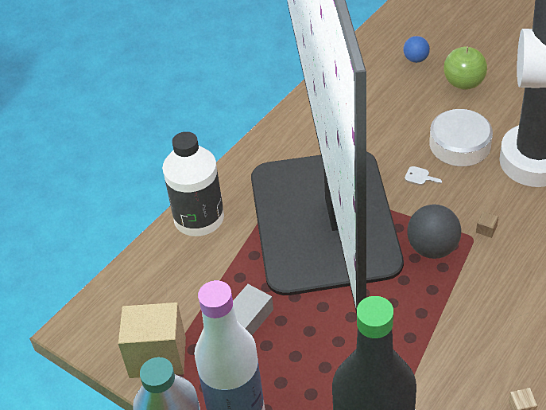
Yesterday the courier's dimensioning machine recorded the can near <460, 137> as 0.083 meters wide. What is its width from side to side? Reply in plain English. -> Based on your figure, 0.083 meters.
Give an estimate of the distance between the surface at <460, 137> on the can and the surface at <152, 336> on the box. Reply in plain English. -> I get 0.497 meters.
